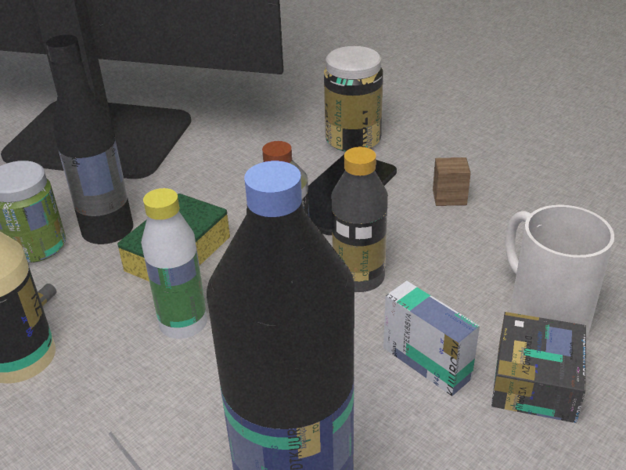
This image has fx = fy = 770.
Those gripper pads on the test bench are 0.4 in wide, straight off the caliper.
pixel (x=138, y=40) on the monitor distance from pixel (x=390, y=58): 17.6 in.
